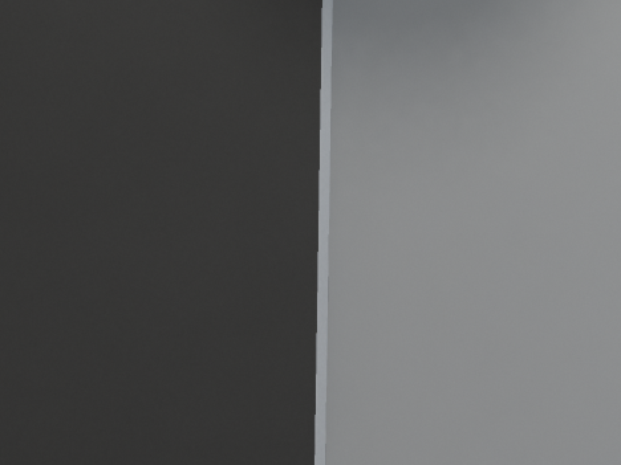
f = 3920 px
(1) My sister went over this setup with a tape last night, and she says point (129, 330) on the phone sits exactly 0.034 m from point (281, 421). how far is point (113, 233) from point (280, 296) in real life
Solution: 0.034 m
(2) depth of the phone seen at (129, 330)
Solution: The depth is 0.747 m.
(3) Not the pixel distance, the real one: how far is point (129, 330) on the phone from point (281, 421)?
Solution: 0.034 m
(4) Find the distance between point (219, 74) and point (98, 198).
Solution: It comes to 0.033 m.
